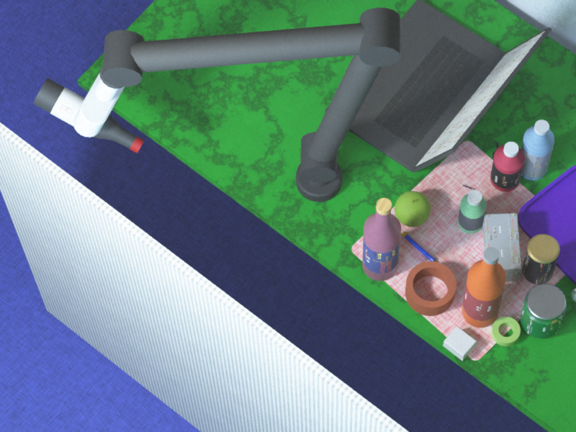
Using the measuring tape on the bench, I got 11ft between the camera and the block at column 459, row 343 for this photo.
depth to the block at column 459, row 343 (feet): 11
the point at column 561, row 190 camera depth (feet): 11.5
